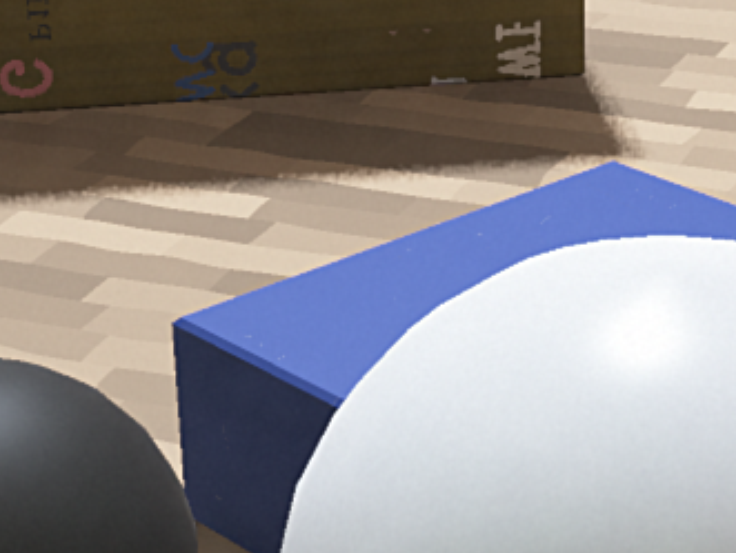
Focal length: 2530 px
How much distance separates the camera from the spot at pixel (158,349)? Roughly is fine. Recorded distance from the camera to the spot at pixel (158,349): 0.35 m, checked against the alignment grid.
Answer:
0.35 m
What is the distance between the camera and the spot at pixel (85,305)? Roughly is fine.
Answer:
0.36 m
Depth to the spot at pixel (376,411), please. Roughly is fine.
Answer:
0.2 m
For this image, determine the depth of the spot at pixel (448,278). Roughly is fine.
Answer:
0.3 m
